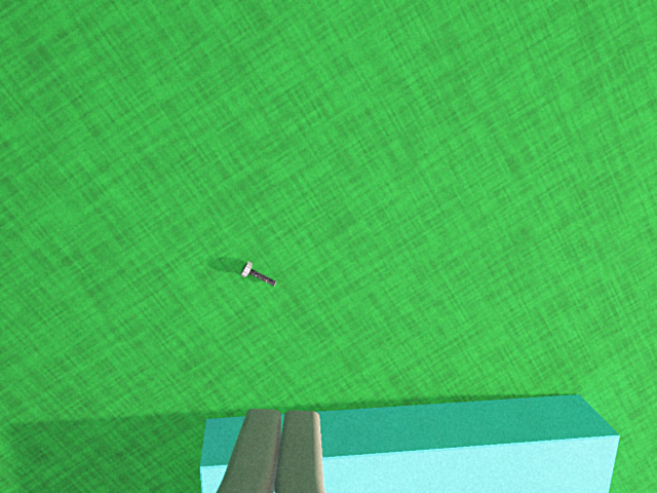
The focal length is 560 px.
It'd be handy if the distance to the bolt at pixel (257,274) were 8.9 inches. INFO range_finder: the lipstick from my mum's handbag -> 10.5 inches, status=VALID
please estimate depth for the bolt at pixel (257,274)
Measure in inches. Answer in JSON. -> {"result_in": 10}
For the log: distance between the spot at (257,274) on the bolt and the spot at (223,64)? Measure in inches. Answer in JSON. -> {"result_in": 3.6}
